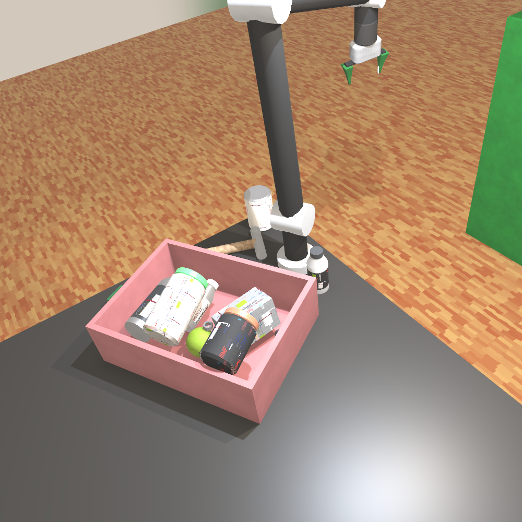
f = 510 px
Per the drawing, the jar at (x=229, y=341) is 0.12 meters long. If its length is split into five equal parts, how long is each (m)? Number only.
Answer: 0.024
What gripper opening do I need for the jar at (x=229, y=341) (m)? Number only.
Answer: 0.077
